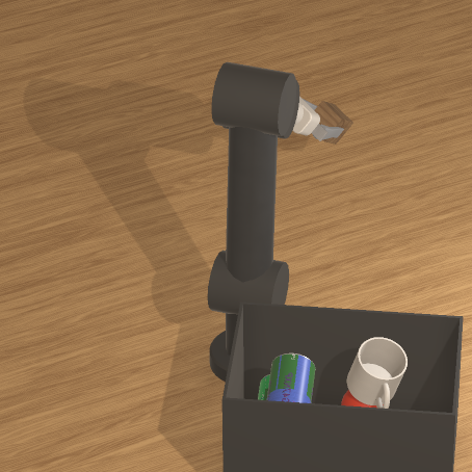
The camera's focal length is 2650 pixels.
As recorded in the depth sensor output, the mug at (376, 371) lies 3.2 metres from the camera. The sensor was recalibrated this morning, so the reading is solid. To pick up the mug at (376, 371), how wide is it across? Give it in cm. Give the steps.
Distance = 320.0 cm (from the question)
Edge pixels: (353, 360), (399, 381)
Apparent size = √((399 − 353)² + (381 − 360)²) = 51 px
Physical size = distance × apparent size / focal length = 320.0 × 51 / 2650 = 6.2 cm
